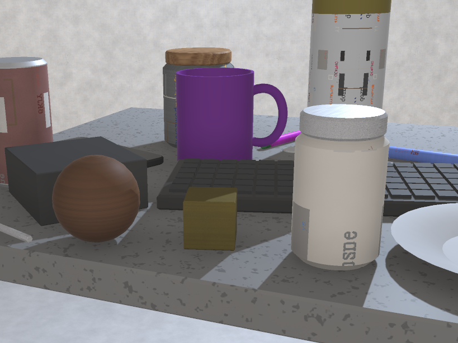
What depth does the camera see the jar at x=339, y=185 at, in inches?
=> approx. 16.6 inches
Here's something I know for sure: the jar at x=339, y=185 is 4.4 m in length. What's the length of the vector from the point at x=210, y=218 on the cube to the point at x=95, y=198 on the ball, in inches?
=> approx. 3.3 inches
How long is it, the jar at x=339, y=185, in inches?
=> That 4.4 m doesn't fit this picture. I'd estimate 4.4 inches.
